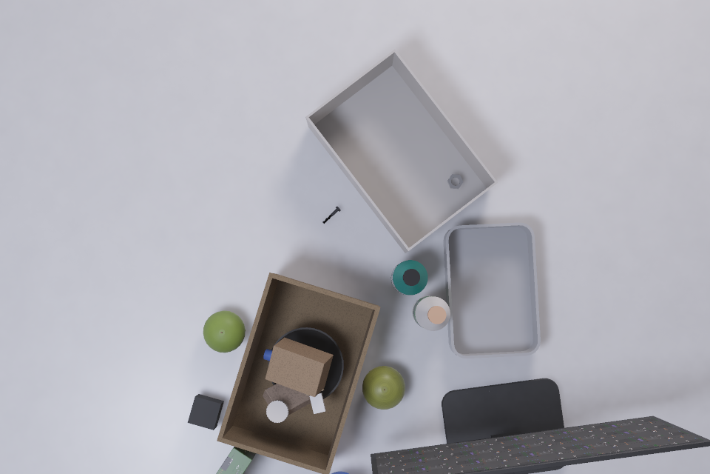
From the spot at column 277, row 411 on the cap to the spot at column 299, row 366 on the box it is 0.1 meters.
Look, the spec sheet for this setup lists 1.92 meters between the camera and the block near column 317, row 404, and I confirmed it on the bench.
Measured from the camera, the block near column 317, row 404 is 1.92 meters away.
